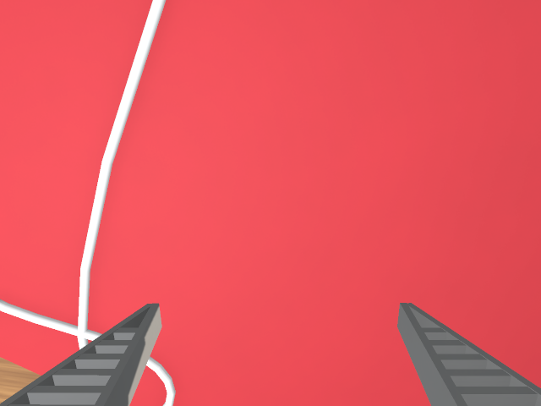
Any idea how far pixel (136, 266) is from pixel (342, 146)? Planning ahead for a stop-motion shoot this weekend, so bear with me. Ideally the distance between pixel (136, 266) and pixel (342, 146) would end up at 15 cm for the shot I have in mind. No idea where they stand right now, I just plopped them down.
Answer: 13.1 cm
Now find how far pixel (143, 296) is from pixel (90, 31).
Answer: 14.2 cm
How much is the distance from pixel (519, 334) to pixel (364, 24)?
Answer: 19.8 cm
